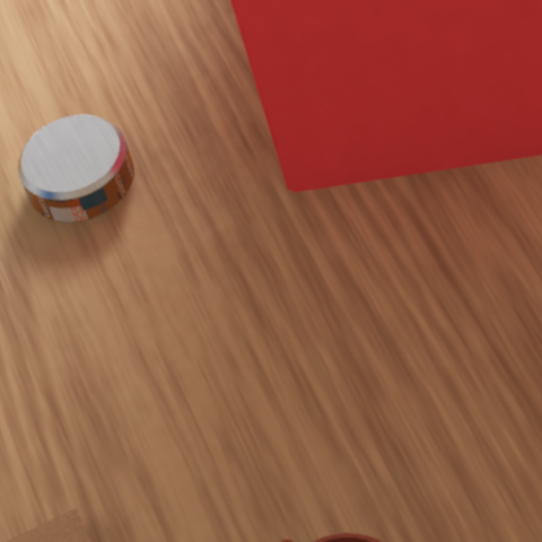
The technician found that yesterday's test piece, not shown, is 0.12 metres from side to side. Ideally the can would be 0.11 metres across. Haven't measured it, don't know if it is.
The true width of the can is 0.08 metres.
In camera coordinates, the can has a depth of 1.92 metres.
